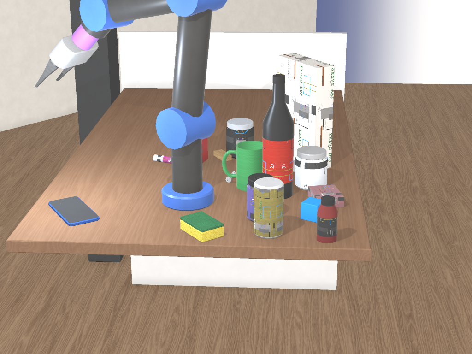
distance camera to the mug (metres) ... 2.09
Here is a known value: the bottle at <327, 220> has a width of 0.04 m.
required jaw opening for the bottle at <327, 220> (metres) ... 0.04
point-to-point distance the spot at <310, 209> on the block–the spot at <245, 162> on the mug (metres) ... 0.23
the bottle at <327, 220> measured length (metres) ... 0.1
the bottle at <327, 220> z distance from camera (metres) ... 1.7
